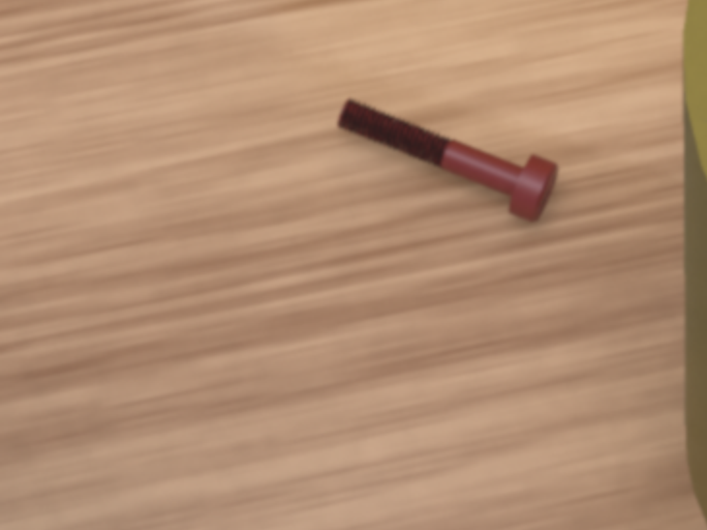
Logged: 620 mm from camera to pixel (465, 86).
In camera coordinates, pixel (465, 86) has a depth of 620 mm.
